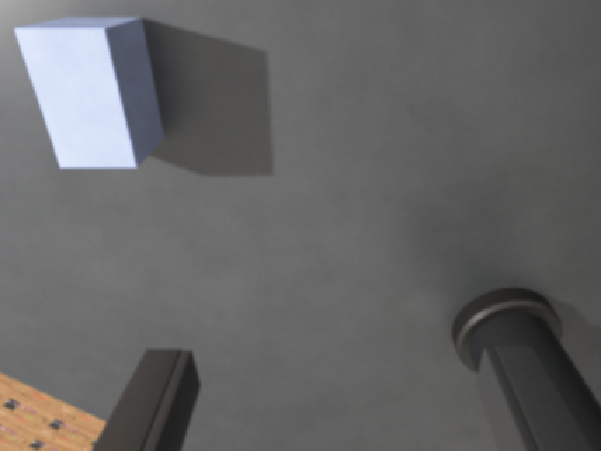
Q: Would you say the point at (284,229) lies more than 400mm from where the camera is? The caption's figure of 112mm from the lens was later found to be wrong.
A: no
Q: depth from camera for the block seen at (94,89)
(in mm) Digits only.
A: 238
